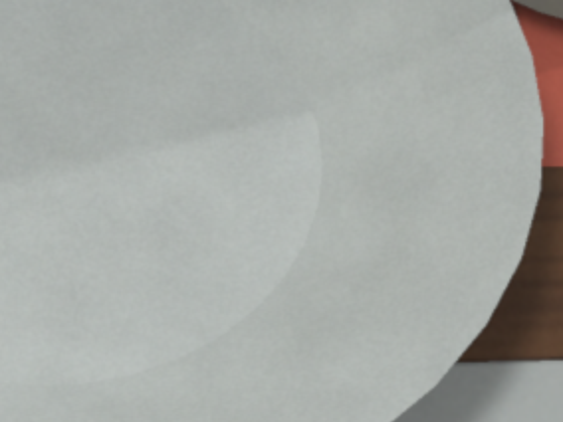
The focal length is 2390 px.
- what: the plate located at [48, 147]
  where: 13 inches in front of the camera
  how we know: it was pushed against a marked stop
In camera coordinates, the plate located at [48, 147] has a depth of 13 inches.
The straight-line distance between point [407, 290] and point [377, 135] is 1.2 inches.
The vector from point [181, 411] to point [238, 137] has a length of 1.9 inches.
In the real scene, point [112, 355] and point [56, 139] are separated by 1.4 inches, point to point.
